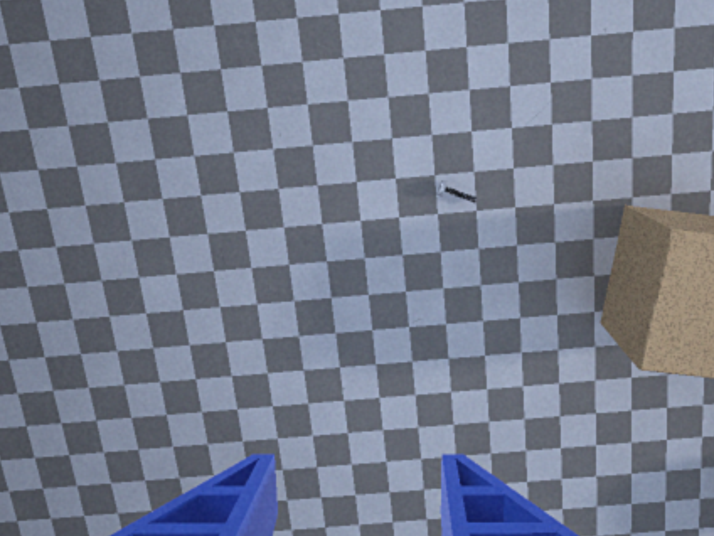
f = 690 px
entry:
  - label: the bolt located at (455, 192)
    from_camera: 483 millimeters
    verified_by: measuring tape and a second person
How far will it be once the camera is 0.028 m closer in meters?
0.455 m.
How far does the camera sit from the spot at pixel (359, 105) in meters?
0.481 m.
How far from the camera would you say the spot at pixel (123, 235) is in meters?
0.516 m.
